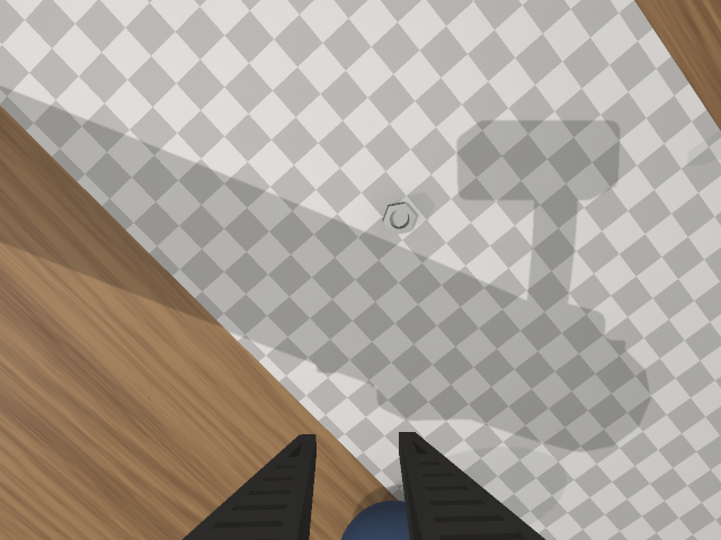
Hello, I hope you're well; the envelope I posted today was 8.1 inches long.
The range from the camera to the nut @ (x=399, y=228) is 8.8 inches.
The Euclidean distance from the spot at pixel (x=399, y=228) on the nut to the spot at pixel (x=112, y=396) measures 6.5 inches.
